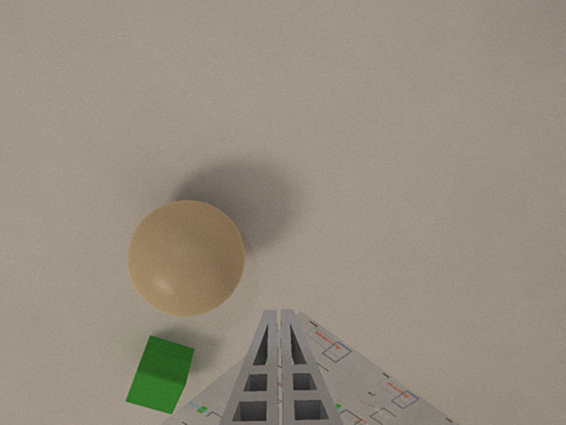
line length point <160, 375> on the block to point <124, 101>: 16.1 centimeters
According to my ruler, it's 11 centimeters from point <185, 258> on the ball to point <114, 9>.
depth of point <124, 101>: 21.5 centimeters
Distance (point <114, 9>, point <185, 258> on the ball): 11 centimeters
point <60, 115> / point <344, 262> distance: 16.4 centimeters
